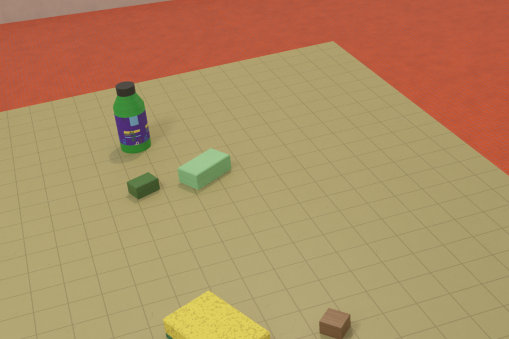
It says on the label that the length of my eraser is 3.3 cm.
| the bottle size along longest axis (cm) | 11.5 |
